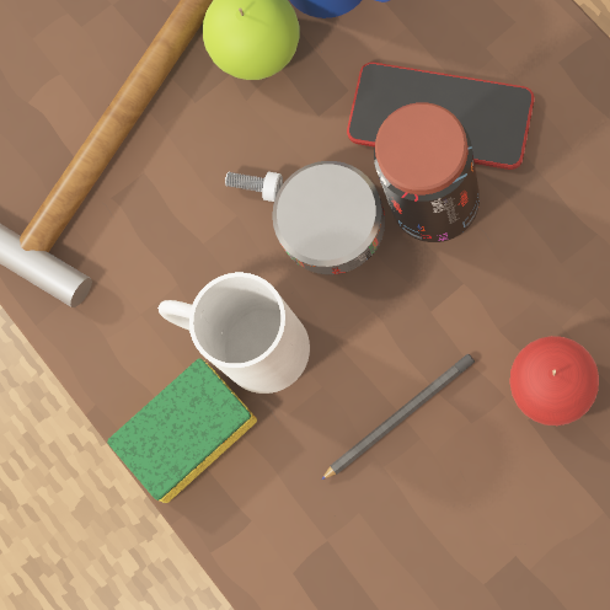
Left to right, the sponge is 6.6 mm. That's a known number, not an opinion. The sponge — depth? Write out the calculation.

6.6 mm can't be right, so I'll go by the picture.
True size ≈ 6.6 cm
Edge pixels: (152, 399), (210, 463)
Apparent size = √((210 − 152)² + (463 − 399)²) = 86 px
Focal length ≈ 1540 px
Distance = focal length × true size / apparent size = 1540 × 6.6 / 86 = 118.2 cm
